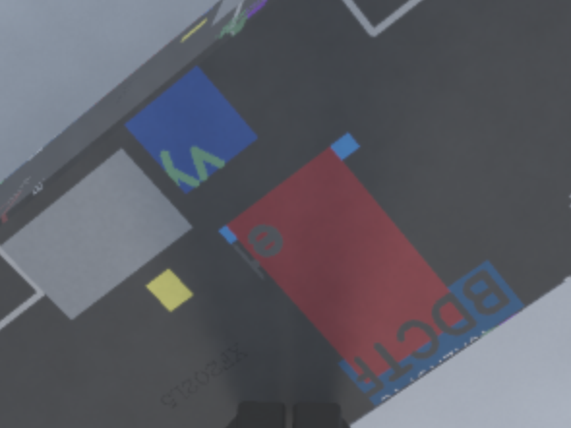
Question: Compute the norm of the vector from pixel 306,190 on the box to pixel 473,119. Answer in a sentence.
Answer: In the real scene, pixel 306,190 on the box and pixel 473,119 are separated by 0.023 meters, point to point.

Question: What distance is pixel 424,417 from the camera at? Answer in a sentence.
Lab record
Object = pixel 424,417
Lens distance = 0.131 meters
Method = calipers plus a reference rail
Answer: Seen from the camera, pixel 424,417 lies at a depth of 0.131 meters.

